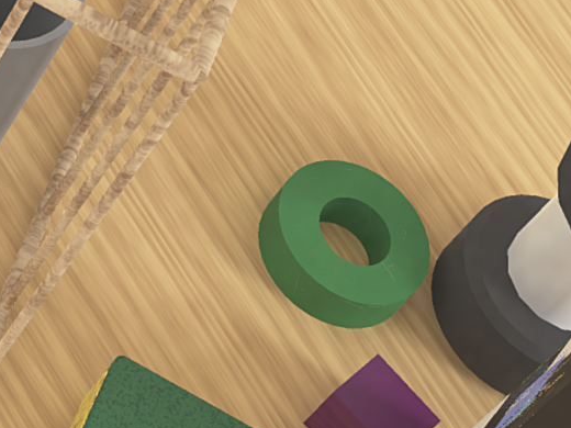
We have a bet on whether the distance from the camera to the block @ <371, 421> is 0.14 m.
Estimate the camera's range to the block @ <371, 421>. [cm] 86.1cm.
